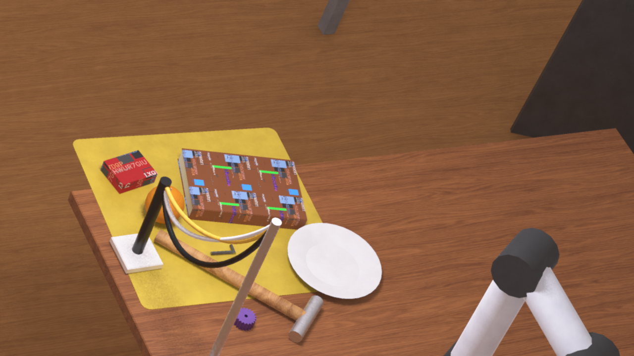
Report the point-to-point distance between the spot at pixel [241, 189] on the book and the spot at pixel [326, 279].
0.24 meters
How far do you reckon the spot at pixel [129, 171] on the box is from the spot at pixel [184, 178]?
0.12 meters
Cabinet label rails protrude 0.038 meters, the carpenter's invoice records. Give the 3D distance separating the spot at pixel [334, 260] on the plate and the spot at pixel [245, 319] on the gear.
0.28 meters
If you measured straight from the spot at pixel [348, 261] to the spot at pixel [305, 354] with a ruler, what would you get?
0.27 meters
